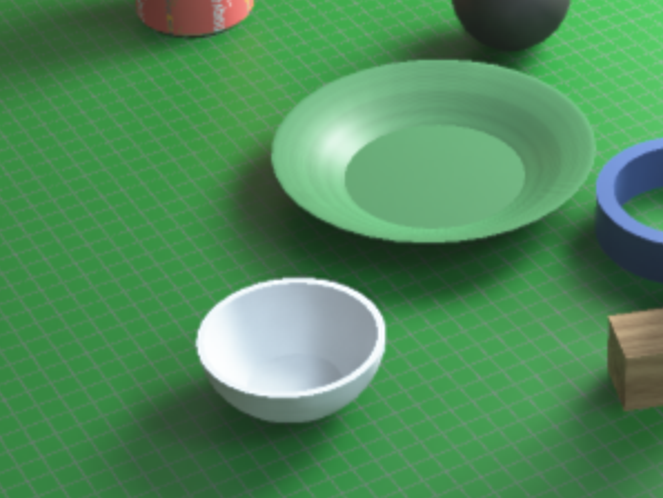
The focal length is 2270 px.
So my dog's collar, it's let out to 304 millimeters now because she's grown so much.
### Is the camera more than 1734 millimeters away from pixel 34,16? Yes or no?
no

